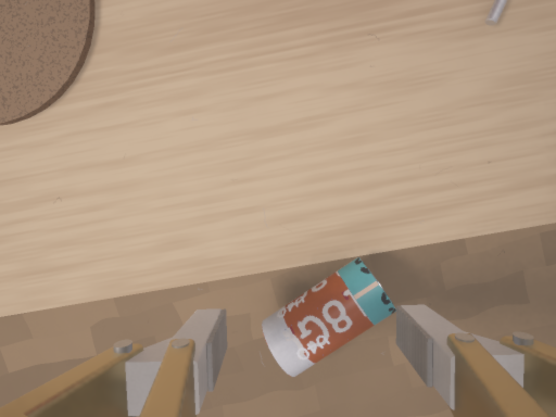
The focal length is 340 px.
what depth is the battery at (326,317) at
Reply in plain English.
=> Maybe 13.1 centimetres.
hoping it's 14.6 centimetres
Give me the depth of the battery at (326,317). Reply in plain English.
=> About 13.1 centimetres from the camera.
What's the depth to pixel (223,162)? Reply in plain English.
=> About 15.3 centimetres from the camera.
